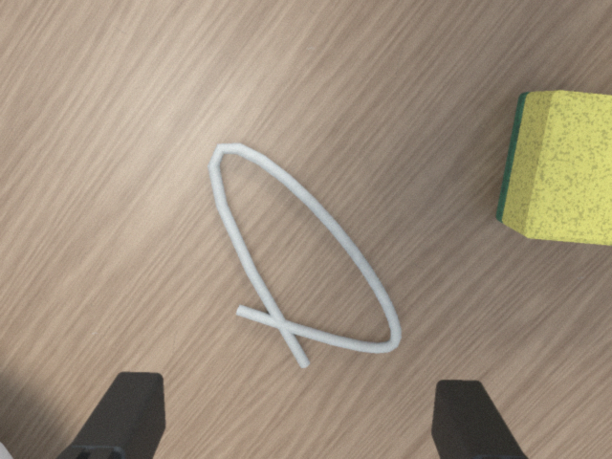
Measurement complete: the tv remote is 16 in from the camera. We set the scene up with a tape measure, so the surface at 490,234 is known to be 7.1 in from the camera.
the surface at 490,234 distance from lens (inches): 7.1
